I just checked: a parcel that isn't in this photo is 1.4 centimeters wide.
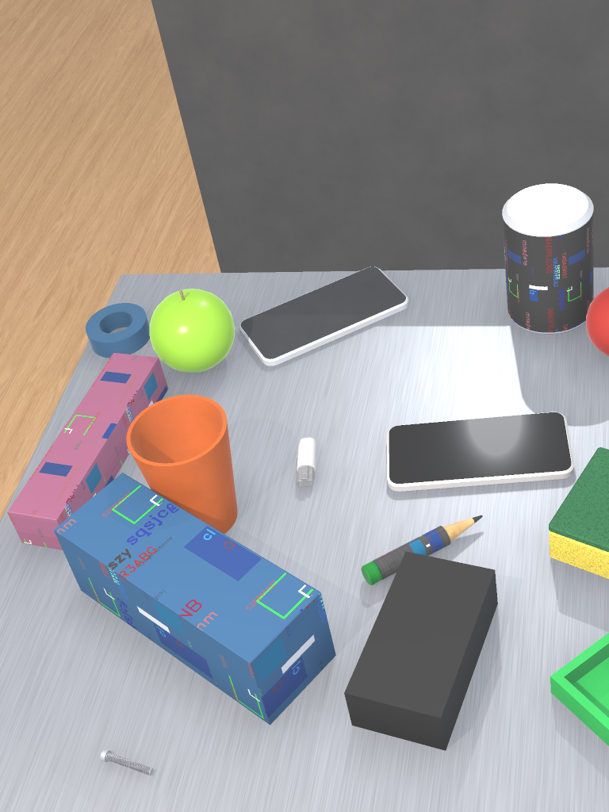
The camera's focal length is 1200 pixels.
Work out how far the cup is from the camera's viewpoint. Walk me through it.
Physical size ≈ 6.6 cm
Opposite edges: (141, 471), (230, 460)
Size in pixels = √((230 - 141)² + (471 - 460)²) = 90 px
Distance = focal length · physical size / size in pixels = 1200 · 6.6 / 90 = 88.0 cm
